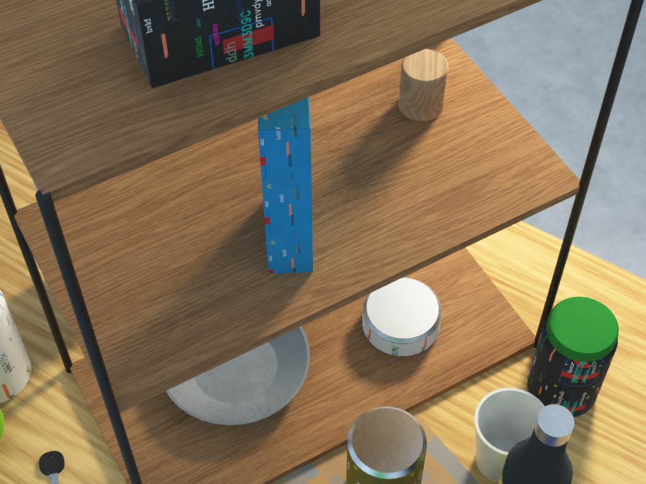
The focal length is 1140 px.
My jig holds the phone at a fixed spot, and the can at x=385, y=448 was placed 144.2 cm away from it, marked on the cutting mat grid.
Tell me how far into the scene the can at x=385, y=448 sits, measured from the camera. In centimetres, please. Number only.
144.2
